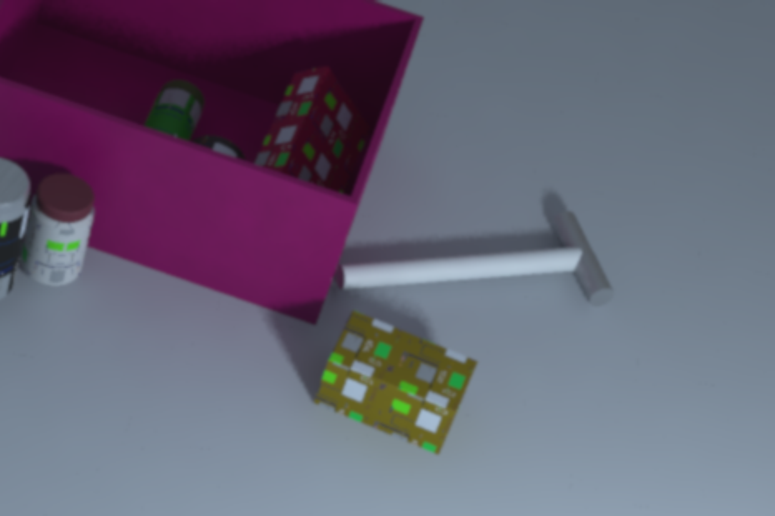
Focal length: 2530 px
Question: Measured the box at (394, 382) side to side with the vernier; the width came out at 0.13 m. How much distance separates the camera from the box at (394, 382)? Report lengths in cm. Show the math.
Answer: True size ~ 13.0 cm (given)
Edge pixels: (332, 355), (458, 408)
Size in the image = sqrt((458 - 332)**2 + (408 - 355)**2) = 137 px
Depth = focal length * true size / size in the image = 2530 * 13.0 / 137 = 240.1 cm
